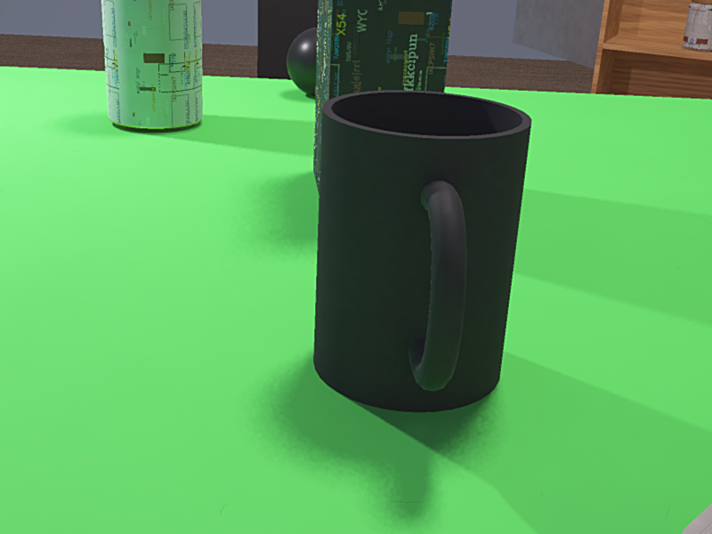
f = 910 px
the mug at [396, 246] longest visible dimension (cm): 11.5
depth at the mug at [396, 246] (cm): 28.2
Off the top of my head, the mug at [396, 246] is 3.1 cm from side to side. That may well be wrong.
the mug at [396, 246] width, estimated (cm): 6.6
